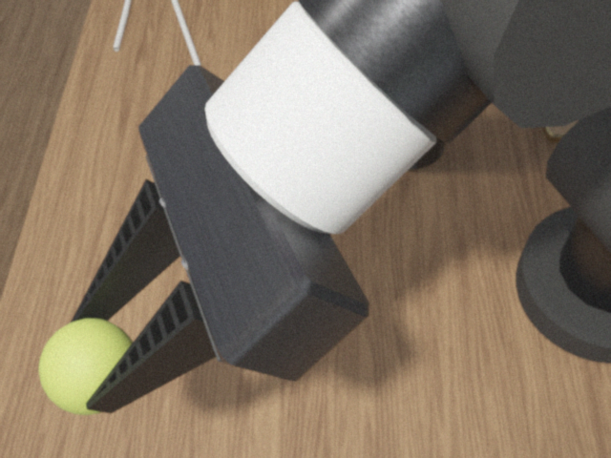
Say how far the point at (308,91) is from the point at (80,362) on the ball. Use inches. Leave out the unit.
5.7
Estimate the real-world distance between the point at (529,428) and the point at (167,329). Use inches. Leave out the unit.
13.7
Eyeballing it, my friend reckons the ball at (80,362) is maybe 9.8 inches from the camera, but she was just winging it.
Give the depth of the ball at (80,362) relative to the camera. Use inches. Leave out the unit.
10.7
